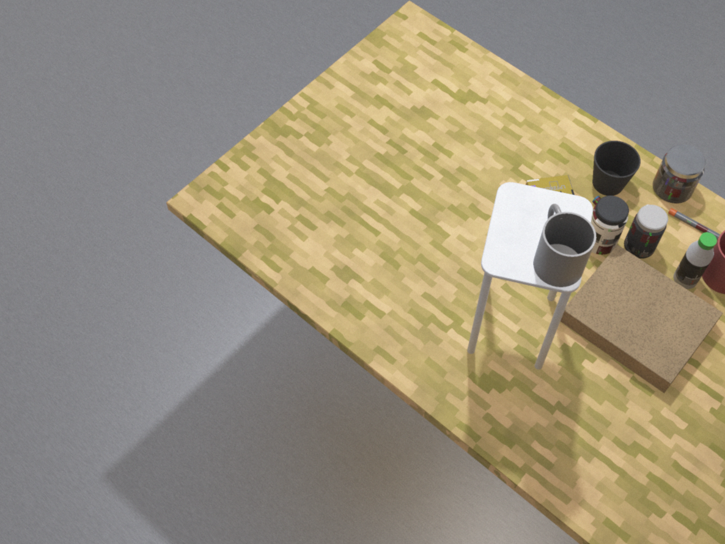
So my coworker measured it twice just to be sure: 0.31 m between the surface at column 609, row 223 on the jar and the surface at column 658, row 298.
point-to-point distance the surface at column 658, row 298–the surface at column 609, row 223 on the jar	0.31 m
